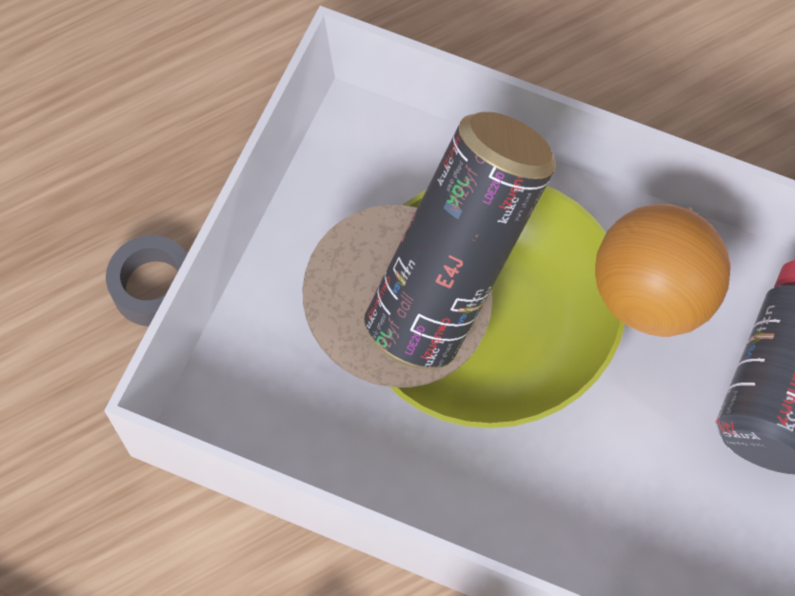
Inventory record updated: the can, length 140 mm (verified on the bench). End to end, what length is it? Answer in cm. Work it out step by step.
Actual size = 14.0 cm (given)
So the length is 14.0 cm.
